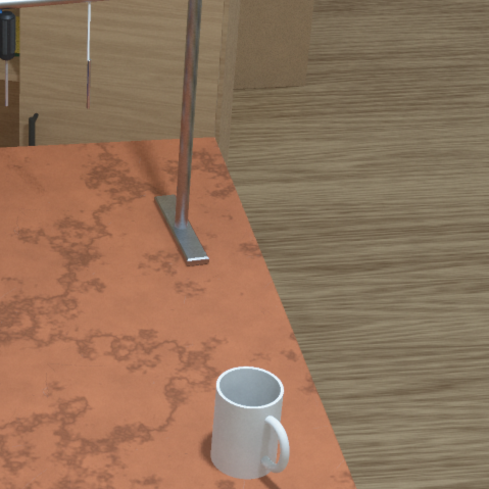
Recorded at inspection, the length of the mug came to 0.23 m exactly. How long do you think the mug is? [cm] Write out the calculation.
Physical span ≈ 23.0 cm (given)
No estimate is needed, so the answer is 23.0 cm.
